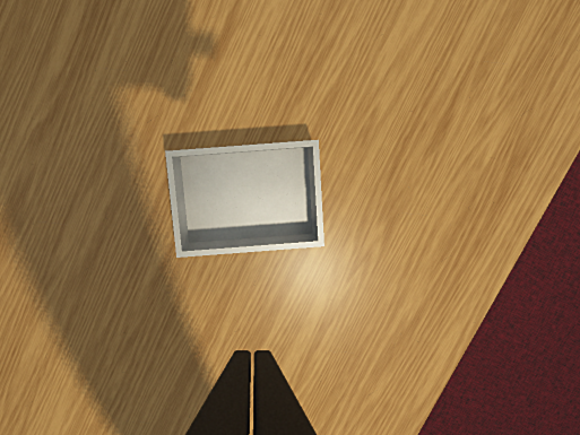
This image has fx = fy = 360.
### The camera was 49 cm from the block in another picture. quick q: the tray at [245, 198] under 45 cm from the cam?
Yes

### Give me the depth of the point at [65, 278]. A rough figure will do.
Roughly 36 cm

